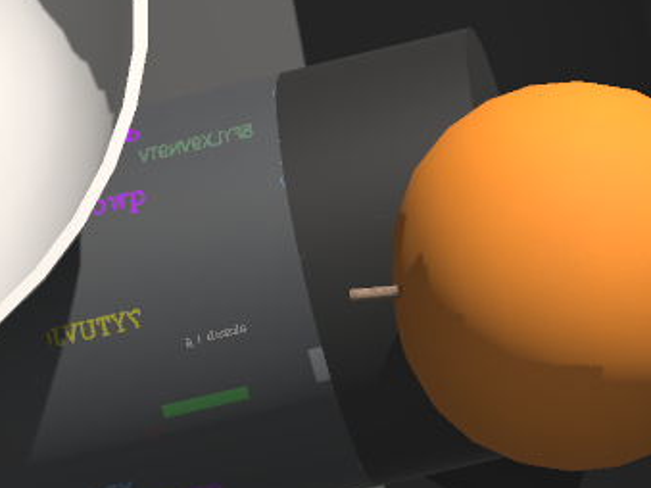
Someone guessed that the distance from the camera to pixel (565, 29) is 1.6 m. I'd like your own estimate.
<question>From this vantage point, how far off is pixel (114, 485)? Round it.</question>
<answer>1.2 m</answer>
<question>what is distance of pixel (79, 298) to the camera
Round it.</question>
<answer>1.2 m</answer>
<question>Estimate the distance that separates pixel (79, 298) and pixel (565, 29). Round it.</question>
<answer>0.2 m</answer>
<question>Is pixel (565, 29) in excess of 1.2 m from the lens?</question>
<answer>yes</answer>
